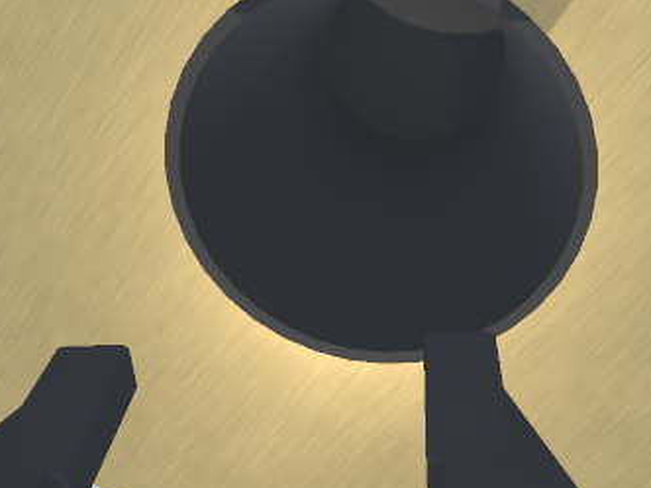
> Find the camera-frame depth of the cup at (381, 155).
roughly 27.8 centimeters
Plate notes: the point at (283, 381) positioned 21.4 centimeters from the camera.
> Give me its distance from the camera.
21.4 centimeters
